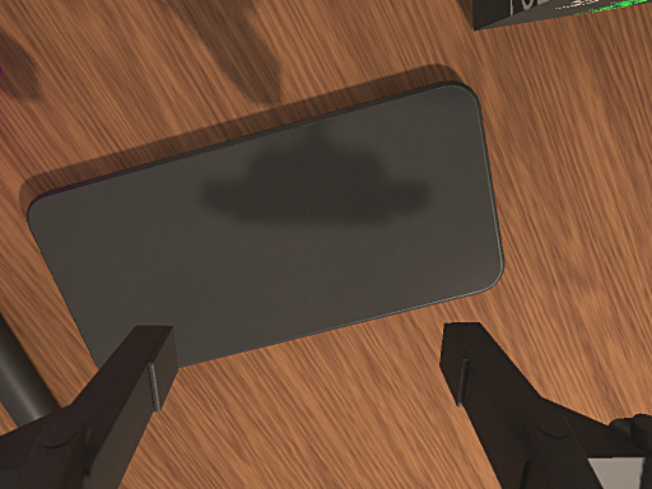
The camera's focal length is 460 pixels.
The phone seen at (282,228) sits 16.2 cm from the camera.
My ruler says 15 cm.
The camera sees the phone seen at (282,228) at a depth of 15 cm.
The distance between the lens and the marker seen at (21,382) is 16.2 cm.
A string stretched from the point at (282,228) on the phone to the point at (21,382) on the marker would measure 10.8 cm.
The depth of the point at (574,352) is 17.5 cm.
